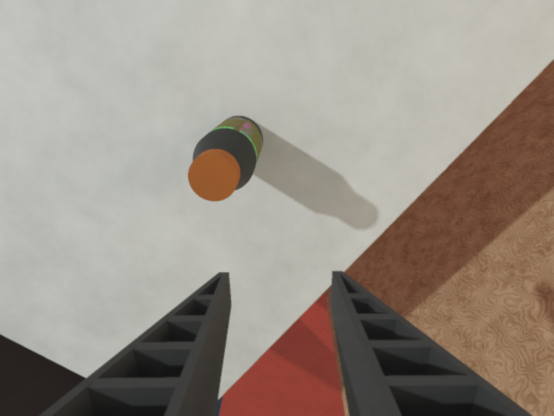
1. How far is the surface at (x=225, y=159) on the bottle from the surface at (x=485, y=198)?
approx. 74.1 cm
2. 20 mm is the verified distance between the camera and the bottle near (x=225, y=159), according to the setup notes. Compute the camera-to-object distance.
Roughly 19.9 cm. The 20 mm figure must have the wrong number or unit.
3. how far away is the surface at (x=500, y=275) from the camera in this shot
approx. 60.6 cm
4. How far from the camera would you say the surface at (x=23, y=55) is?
approx. 29.6 cm
